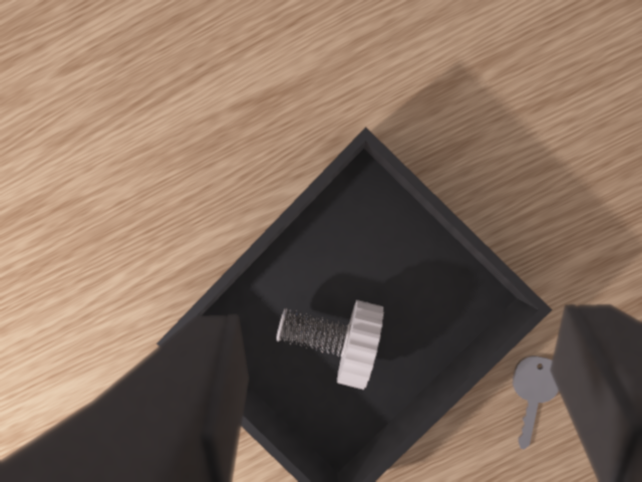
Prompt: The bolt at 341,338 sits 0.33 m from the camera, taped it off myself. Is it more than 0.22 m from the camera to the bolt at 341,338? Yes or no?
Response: yes

